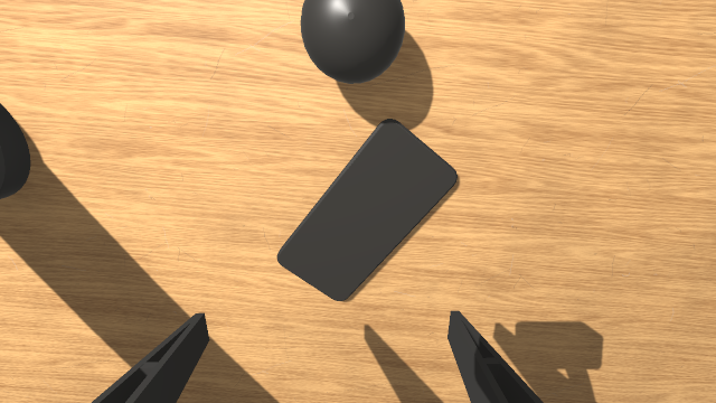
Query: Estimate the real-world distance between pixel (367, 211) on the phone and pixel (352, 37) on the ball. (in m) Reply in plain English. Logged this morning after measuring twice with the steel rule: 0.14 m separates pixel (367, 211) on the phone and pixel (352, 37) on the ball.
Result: No need to estimate: it's 0.14 metres.
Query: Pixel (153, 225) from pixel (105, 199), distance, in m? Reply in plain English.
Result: It comes to 0.047 metres.
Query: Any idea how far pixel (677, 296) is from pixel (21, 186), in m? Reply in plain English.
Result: It comes to 0.637 metres.
